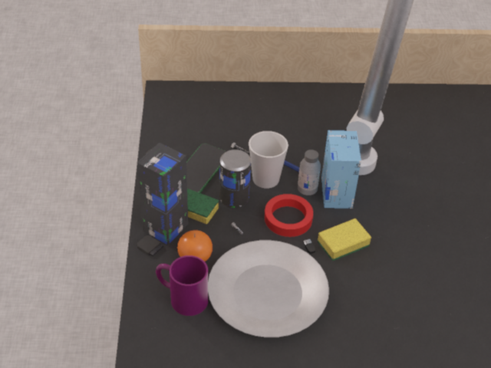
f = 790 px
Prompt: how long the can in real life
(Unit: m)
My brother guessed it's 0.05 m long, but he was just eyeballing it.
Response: It comes to about 0.13 m.

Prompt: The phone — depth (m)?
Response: The phone sits about 1.83 m away.

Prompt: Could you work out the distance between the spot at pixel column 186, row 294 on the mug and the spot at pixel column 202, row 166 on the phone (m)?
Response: About 0.42 m.

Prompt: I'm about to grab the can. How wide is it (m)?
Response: That'd be about 0.06 m.

